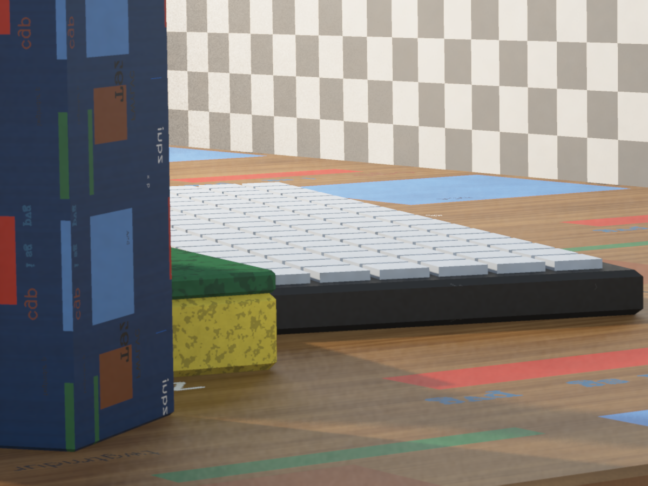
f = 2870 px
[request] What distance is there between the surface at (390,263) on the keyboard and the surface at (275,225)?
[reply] 5.2 inches.
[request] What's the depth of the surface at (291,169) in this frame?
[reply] 59.7 inches.
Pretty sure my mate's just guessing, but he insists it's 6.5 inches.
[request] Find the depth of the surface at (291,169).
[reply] 59.7 inches.
